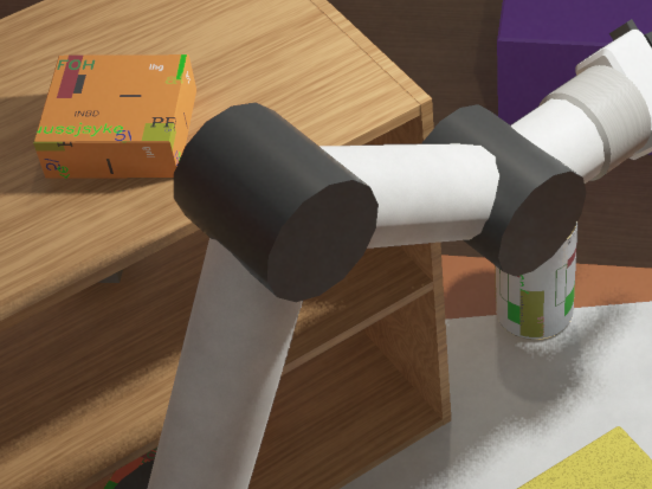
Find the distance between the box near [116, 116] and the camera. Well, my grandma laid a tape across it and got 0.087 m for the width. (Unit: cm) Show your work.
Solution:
Real span = 8.7 cm (your figure)
Endpoints: (42, 116), (191, 116)
Span in pixels = 191 - 42 = 149 px
Focal length ≈ 1500 px
Depth = focal length · real span / span in pixels = 1500 · 8.7 / 149 = 87.6 cm
